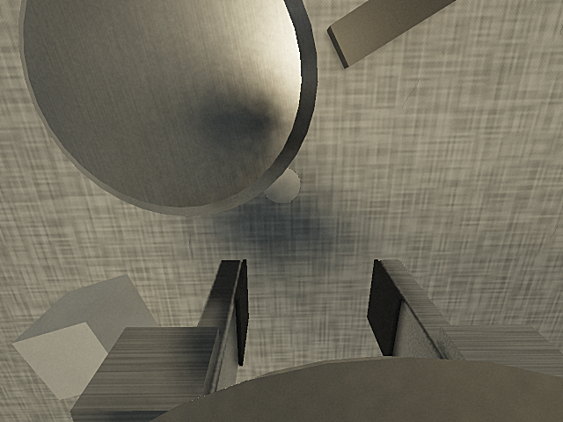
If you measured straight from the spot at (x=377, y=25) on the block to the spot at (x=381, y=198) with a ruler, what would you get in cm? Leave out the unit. 10
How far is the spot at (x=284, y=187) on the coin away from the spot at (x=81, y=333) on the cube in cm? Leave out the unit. 15
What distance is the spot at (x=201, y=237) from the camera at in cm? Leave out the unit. 21
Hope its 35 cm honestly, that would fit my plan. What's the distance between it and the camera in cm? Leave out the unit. 21
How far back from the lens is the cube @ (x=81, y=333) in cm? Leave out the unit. 18
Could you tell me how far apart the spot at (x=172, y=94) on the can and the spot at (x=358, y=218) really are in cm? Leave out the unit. 17
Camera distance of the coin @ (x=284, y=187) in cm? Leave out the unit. 20
